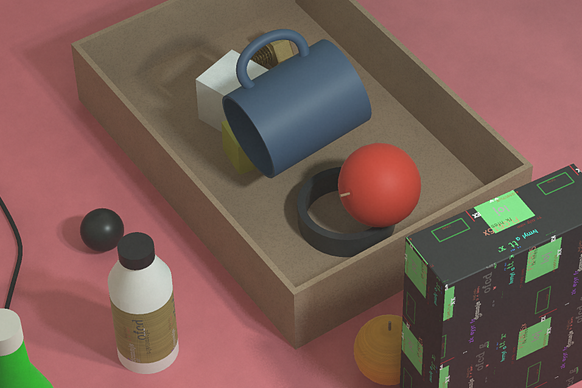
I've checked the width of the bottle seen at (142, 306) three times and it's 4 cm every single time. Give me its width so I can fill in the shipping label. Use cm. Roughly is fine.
4 cm
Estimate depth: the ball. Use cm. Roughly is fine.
125 cm
